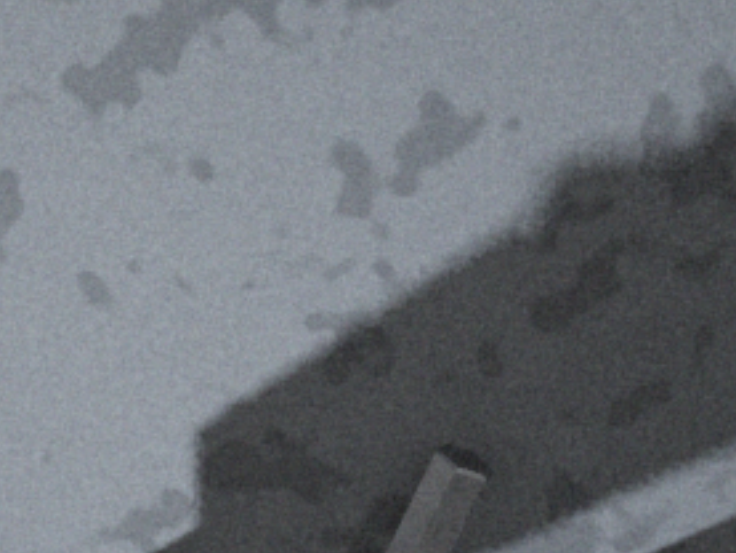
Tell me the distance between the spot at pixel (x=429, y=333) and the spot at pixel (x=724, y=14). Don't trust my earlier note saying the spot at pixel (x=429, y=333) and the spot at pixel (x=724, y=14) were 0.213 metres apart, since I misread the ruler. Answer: around 0.044 metres
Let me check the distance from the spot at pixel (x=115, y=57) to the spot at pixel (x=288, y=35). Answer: around 0.018 metres
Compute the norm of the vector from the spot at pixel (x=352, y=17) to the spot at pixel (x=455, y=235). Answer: around 0.026 metres
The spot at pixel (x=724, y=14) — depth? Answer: around 0.102 metres
